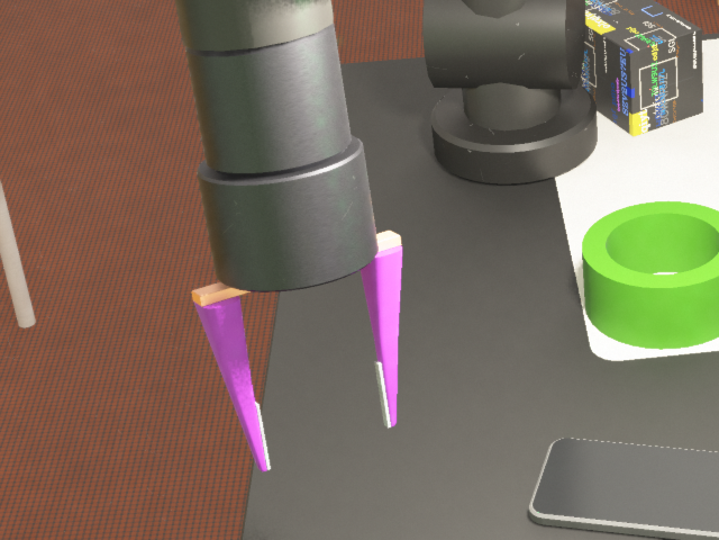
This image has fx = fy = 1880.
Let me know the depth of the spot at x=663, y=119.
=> 1.47 metres
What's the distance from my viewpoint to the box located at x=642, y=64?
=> 1.436 metres
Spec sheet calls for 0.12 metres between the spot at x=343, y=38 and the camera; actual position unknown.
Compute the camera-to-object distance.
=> 3.814 metres
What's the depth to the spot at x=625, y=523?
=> 1.074 metres
